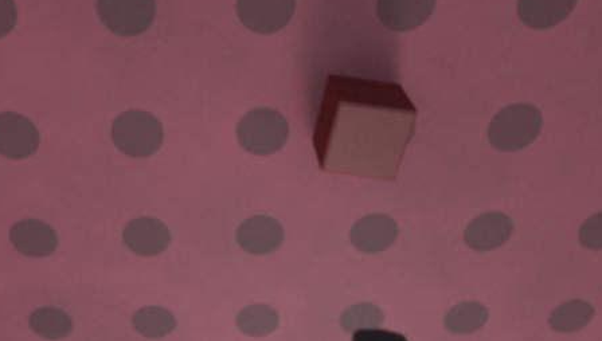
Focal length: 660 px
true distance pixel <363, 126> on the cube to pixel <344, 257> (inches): 3.5
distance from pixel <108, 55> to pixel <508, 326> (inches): 9.8
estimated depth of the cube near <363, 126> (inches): 10.2
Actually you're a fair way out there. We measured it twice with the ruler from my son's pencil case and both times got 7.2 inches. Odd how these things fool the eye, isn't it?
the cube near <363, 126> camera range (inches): 7.2
